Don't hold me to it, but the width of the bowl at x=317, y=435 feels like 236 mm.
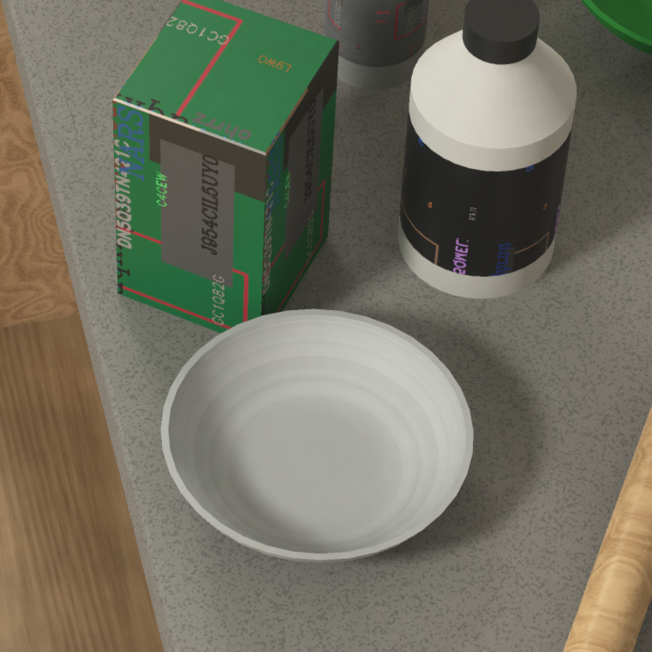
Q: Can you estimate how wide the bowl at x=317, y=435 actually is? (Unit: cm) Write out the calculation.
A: Distance: about 119.3 cm
Edge pixels: (161, 436), (472, 436)
Span in the image = 472 - 161 = 311 px
Focal length: about 2960 px
Physical span = distance * span in the image / focal length = 119.3 * 311 / 2960 = 12.5 cm
